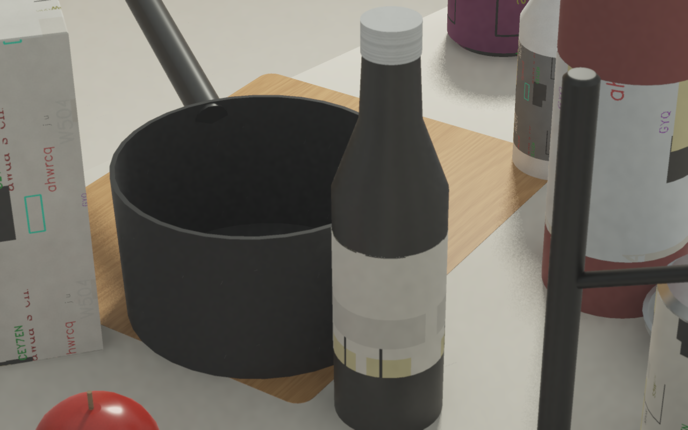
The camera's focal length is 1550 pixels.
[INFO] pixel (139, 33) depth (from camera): 108.1 inches
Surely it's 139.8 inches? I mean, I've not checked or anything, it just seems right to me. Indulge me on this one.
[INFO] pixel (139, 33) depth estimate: 108.1 inches
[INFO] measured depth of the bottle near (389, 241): 30.2 inches
